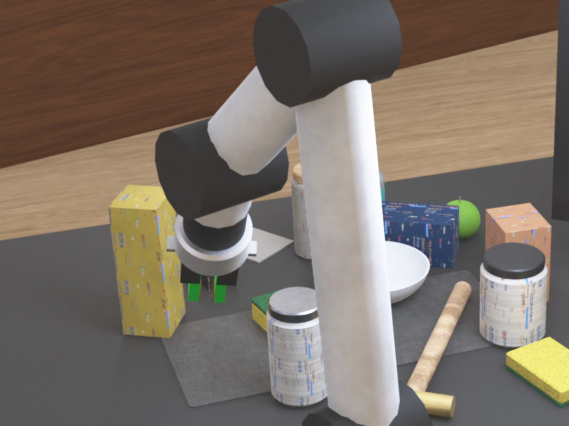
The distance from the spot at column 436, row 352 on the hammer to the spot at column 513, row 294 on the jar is 13 centimetres.
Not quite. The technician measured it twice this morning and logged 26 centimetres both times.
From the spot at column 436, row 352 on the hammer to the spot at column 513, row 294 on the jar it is 26 centimetres.
